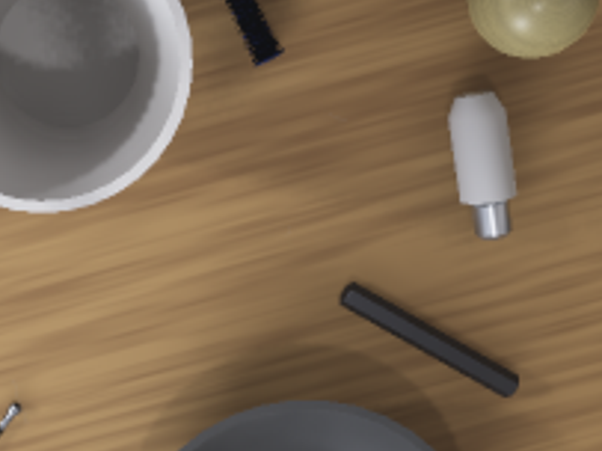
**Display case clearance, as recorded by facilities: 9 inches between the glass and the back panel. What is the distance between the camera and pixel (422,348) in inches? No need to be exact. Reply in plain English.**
Roughly 14 inches from the viewpoint.

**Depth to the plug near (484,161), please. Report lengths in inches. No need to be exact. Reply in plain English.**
About 13 inches from the camera.

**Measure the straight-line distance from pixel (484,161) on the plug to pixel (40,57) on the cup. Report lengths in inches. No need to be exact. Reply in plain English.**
Somewhere around 6 inches.

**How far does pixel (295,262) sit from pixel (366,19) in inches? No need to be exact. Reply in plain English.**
About 3 inches.

